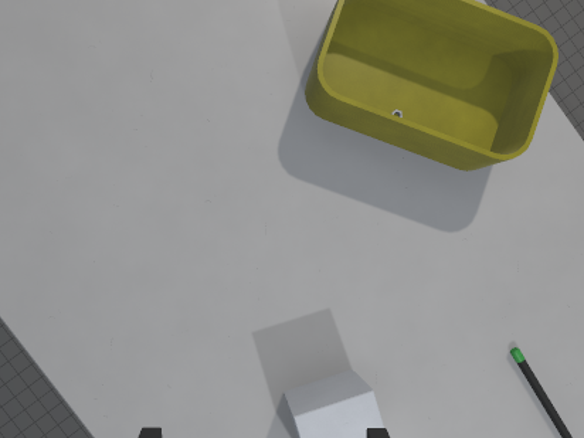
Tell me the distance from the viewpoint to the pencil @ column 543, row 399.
46.6 centimeters.

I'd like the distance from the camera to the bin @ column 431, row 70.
47.4 centimeters.

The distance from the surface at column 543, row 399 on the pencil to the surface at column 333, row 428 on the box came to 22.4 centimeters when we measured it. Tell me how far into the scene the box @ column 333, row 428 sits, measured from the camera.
37.9 centimeters.

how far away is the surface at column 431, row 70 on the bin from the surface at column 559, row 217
19.1 centimeters.

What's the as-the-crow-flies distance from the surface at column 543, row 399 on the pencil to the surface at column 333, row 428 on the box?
22.4 centimeters.

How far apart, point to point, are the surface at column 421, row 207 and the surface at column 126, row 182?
27.8 centimeters.

